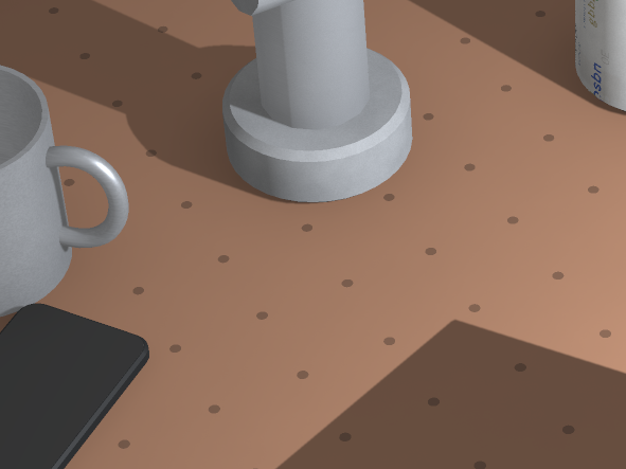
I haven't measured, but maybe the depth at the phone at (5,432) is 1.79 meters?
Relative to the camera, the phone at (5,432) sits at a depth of 1.29 meters.
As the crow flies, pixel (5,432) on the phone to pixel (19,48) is 0.3 meters.
